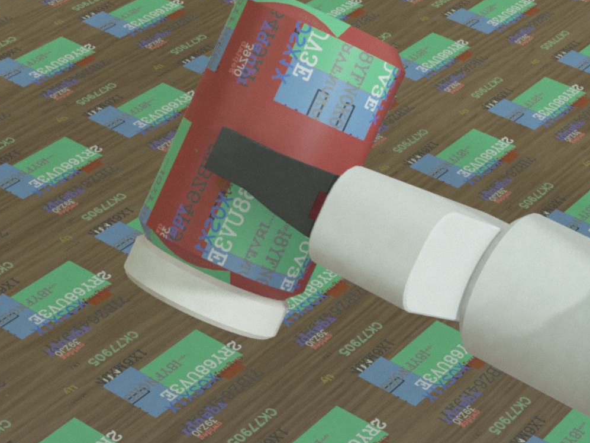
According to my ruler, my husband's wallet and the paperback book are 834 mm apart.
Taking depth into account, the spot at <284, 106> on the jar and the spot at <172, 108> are 1543 mm apart.
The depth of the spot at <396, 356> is 1680 mm.
